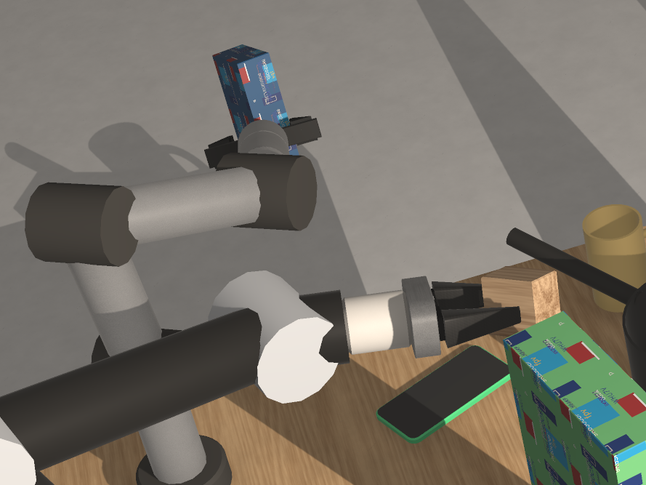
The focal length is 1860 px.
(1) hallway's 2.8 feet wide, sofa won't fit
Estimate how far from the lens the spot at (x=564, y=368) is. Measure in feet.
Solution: 5.4 feet
